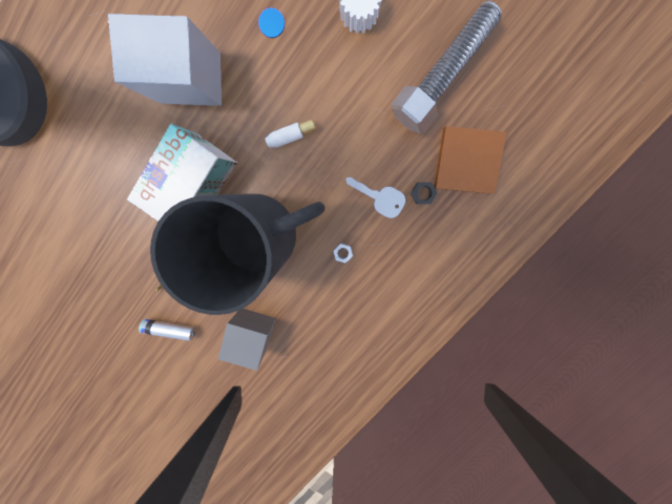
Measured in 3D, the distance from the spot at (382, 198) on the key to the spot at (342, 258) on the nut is 0.066 meters.
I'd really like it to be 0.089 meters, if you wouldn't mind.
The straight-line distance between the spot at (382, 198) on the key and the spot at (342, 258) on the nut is 0.066 meters.
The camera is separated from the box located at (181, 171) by 0.237 meters.
